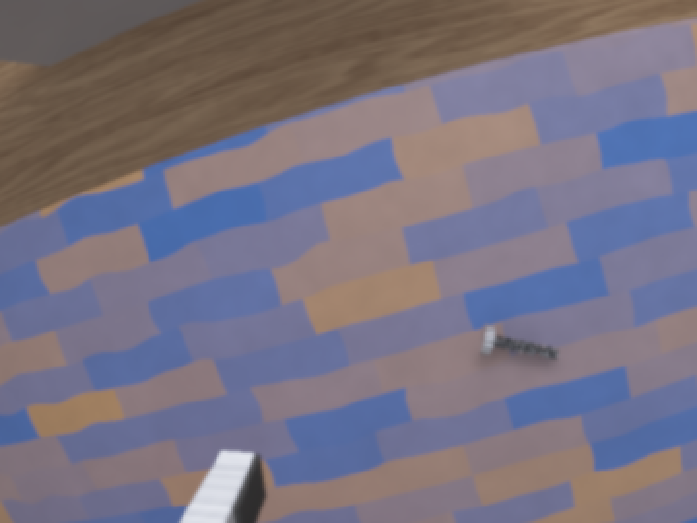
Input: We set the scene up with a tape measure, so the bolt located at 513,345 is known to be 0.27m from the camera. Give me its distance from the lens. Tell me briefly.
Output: The distance from the camera to the bolt located at 513,345 is 0.27m.
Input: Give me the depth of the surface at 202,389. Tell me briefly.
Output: The camera sees the surface at 202,389 at a depth of 0.3m.
